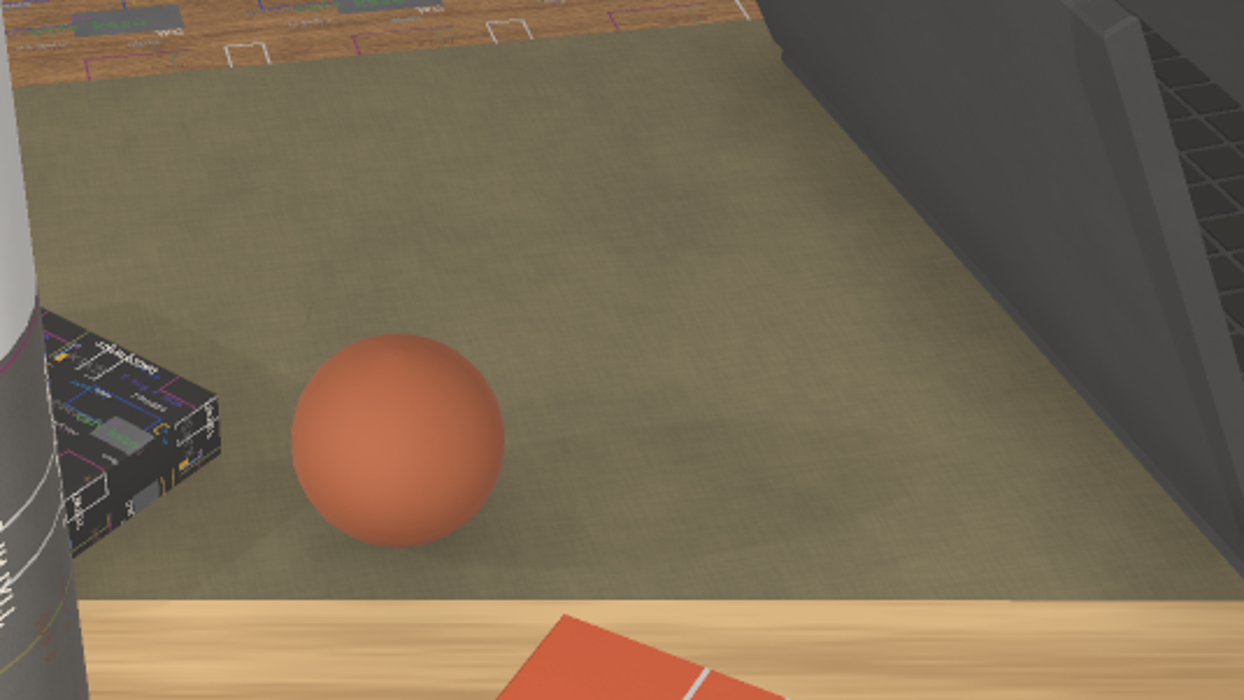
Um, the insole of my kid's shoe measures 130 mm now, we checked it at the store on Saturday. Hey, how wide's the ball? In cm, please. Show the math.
Depth: about 59.0 cm
Edge pixels: (322, 365), (472, 515)
Span in the image = sqrt((472 - 322)^2 + (515 - 365)^2) = 212 px
Focal length: about 2300 px
Real span = depth * span in the image / focal length = 59.0 * 212 / 2300 = 5.4 cm
